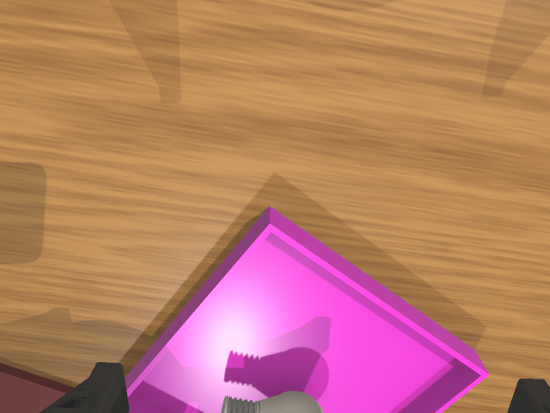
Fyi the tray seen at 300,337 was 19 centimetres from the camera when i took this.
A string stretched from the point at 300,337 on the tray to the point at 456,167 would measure 9.3 centimetres.
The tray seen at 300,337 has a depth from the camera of 19 centimetres.
